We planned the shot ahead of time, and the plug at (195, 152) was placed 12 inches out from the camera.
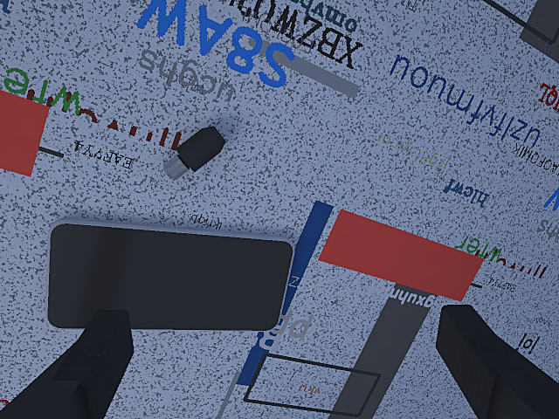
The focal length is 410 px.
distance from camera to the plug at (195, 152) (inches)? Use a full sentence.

The plug at (195, 152) sits 12 inches from the camera.

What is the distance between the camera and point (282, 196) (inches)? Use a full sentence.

Along the camera's viewing axis, point (282, 196) is 14.1 inches out.

